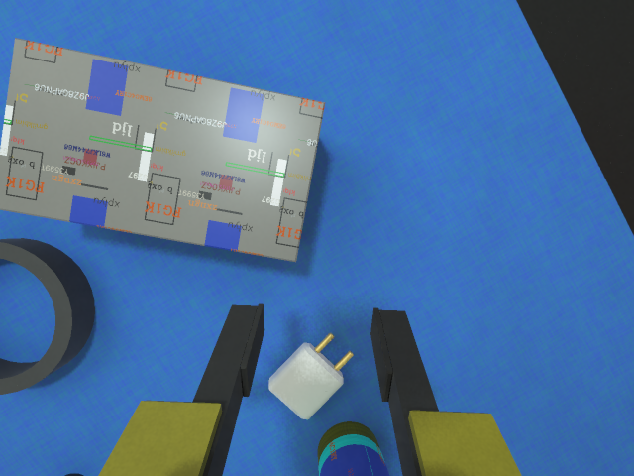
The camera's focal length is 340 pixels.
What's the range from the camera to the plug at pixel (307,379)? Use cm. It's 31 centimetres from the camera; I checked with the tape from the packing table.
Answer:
31 cm
